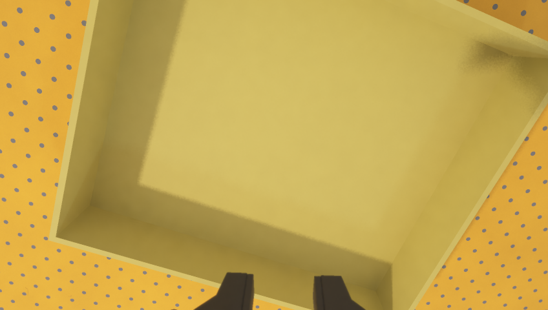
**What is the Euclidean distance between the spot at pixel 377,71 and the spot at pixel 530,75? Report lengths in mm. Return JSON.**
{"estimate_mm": 97}

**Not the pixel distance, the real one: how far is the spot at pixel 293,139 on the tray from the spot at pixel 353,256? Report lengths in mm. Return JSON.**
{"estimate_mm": 122}

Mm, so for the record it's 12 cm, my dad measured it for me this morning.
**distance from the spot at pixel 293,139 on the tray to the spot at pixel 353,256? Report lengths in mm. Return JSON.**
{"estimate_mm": 120}

